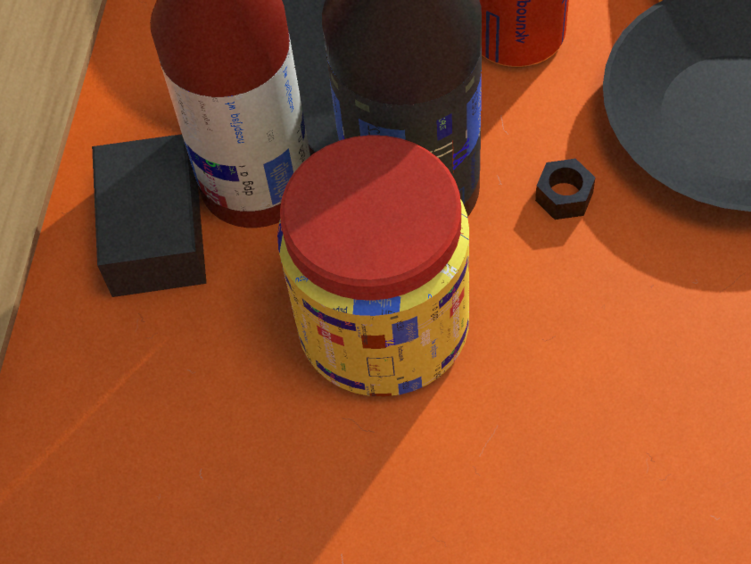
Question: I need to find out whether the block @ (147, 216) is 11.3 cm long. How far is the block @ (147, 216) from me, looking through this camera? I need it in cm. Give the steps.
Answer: Real size ≈ 7.4 cm
Edges: (140, 140), (153, 290)
Apparent size = √((153 - 140)² + (290 - 140)²) = 151 px
Focal length ≈ 1350 px
Depth = focal length × real size / apparent size = 1350 × 7.4 / 151 = 66.2 cm
